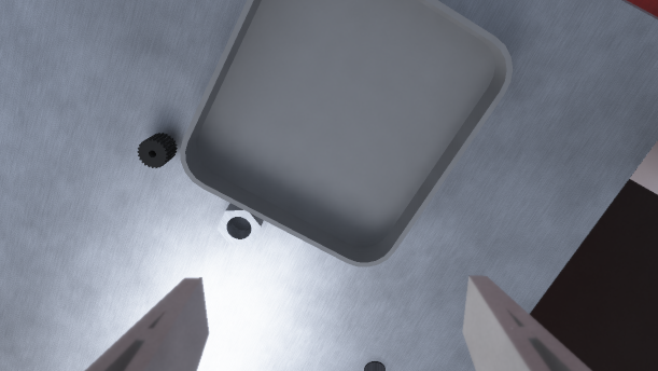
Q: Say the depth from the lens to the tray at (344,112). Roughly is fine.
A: Around 14 inches.
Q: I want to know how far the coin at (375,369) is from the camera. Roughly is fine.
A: I'd estimate 17 inches.
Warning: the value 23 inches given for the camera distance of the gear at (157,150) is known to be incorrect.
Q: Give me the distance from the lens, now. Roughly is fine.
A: Depth: 14 inches.
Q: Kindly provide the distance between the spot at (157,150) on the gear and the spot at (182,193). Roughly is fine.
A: Approximately 2 inches.
